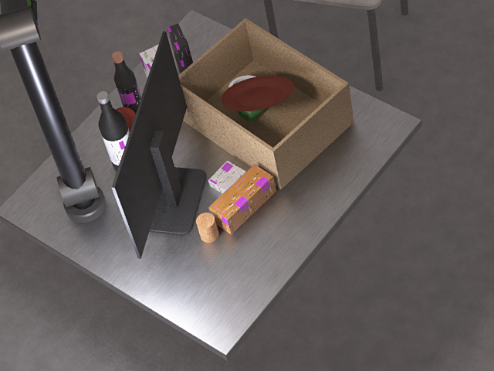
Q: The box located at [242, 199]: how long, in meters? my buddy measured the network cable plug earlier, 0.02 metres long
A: Probably 0.2 metres.
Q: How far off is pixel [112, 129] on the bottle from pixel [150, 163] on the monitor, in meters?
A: About 0.2 metres, straight-line.
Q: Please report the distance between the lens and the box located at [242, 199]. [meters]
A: Depth: 3.81 metres.
